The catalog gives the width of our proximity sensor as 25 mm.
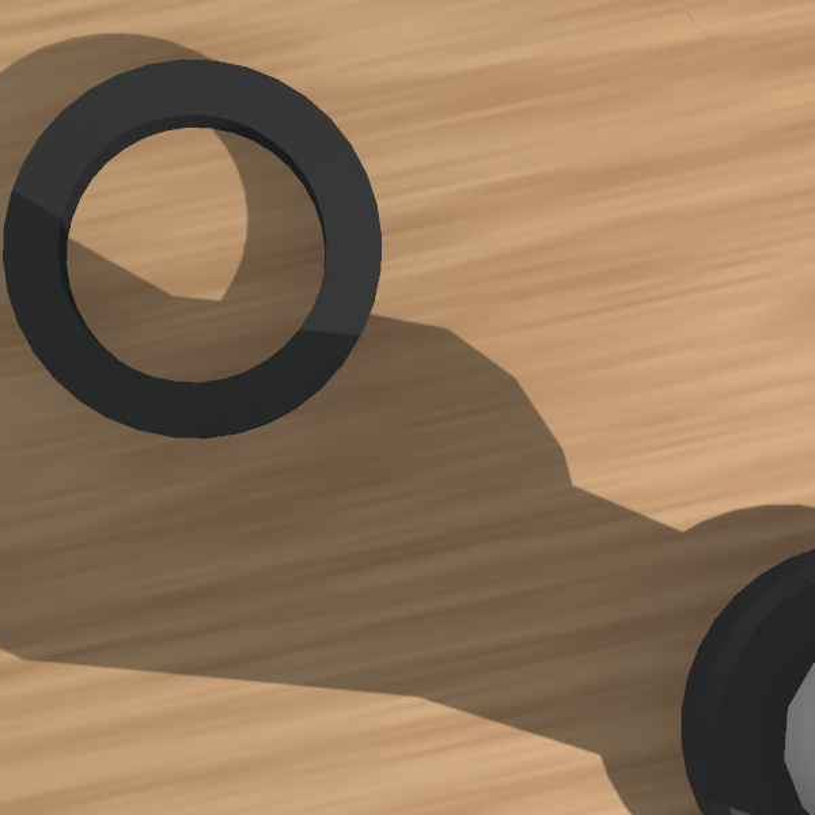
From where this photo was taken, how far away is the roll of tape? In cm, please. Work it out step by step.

True span: about 10.7 cm
Edges: (3, 249), (381, 249)
Span in pixels = 381 - 3 = 378 px
Focal length: about 2120 px
Depth = focal length * true span / span in pixels = 2120 * 10.7 / 378 = 60.0 cm
